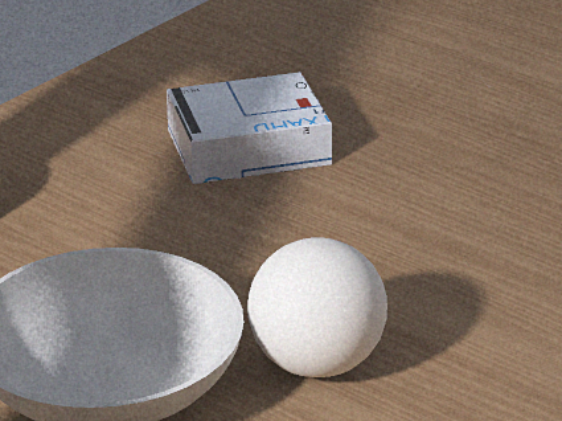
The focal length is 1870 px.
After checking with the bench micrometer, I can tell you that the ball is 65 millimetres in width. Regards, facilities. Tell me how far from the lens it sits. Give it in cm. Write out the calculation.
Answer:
Actual size ≈ 6.5 cm (given)
Edges: (249, 307), (386, 307)
Size in pixels = 386 − 249 = 137 px
Distance = focal length × actual size / size in pixels = 1870 × 6.5 / 137 = 88.7 cm
